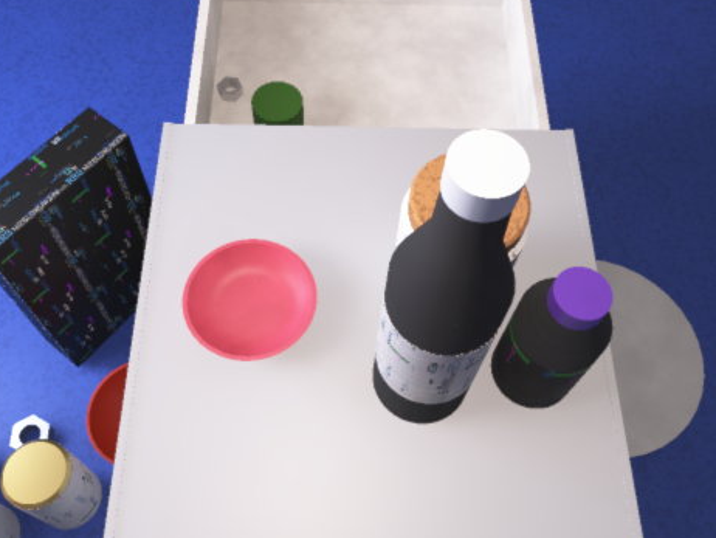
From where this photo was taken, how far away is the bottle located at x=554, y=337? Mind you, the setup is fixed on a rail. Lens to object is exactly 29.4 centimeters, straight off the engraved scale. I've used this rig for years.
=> 29.4 centimeters
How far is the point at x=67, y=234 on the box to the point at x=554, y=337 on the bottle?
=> 37.1 centimeters
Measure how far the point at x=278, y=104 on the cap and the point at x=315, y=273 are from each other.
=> 14 centimeters
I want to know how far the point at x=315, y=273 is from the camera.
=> 37.5 centimeters
